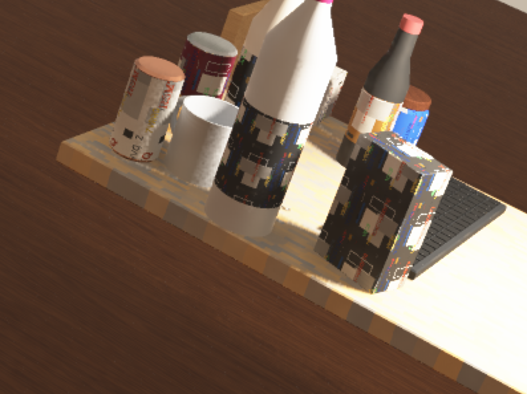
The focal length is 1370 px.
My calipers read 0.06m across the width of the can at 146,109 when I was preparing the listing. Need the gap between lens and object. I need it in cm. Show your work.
True span ≈ 6.0 cm (as stated)
Opposite edges: (122, 101), (170, 117)
Span in pixels = √((170 - 122)² + (117 - 101)²) = 51 px
Distance = focal length · true span / span in pixels = 1370 · 6.0 / 51 = 161.2 cm
